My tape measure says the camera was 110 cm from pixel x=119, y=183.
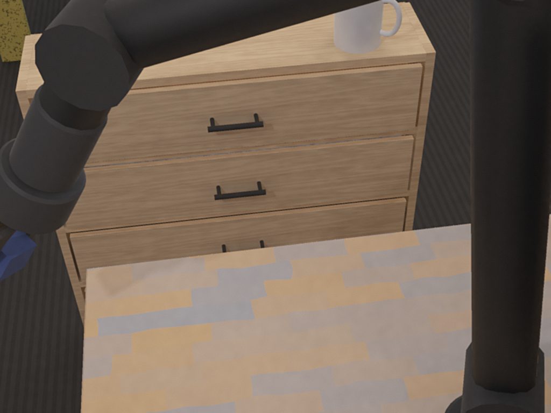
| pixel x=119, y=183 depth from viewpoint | 110 cm |
